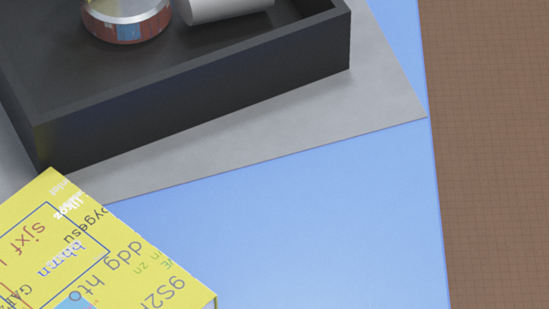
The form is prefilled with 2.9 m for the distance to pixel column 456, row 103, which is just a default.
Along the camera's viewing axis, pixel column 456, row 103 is 2.5 m out.
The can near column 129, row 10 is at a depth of 1.6 m.
